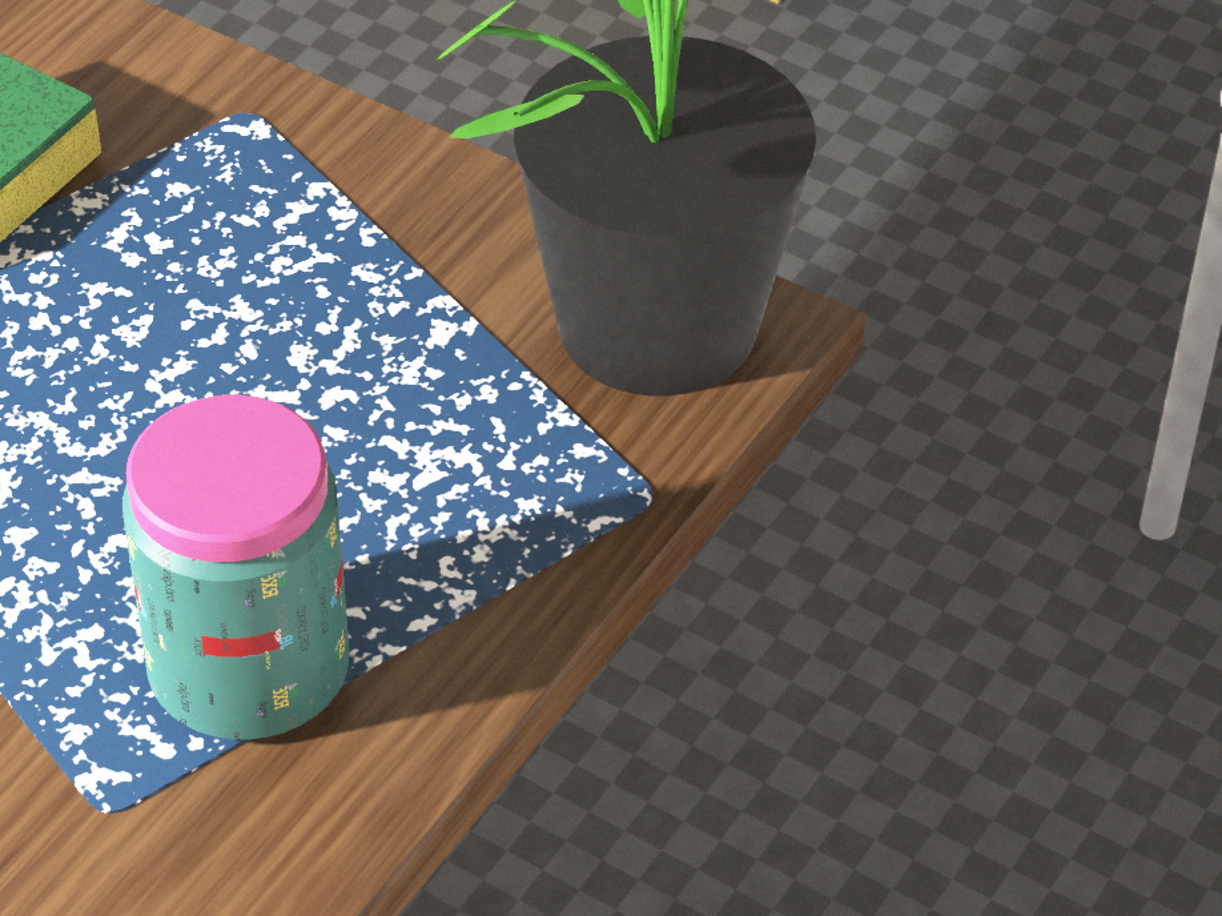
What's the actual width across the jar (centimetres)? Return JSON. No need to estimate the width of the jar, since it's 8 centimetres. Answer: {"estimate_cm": 8}
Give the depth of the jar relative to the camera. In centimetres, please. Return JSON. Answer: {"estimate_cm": 116.9}
